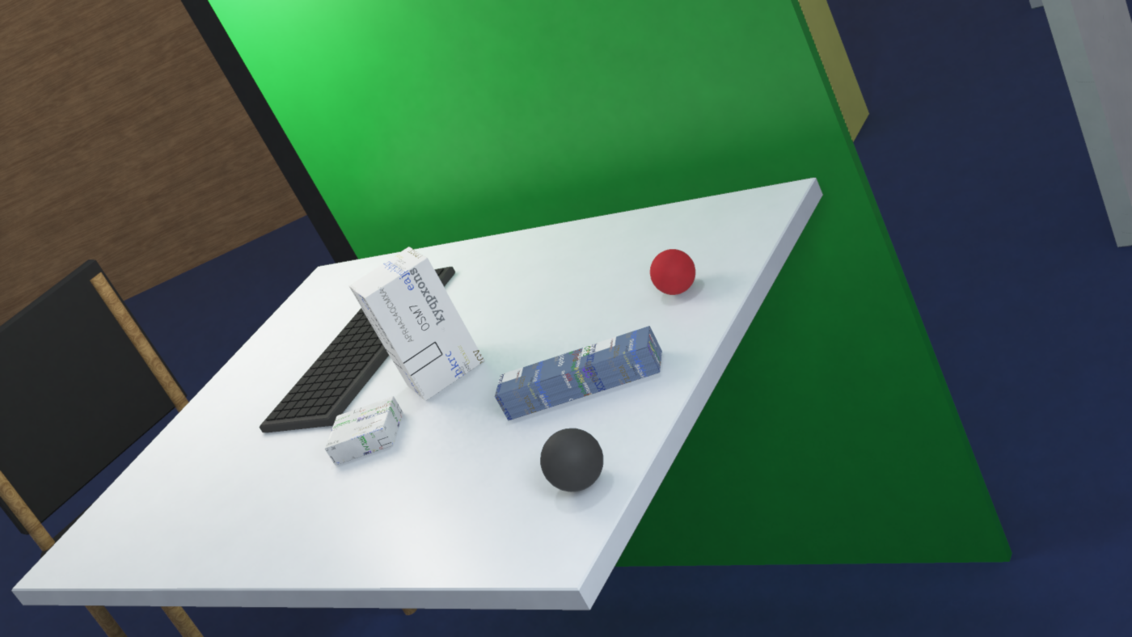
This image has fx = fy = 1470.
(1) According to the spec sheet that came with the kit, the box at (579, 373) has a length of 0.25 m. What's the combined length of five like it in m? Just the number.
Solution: 1.25
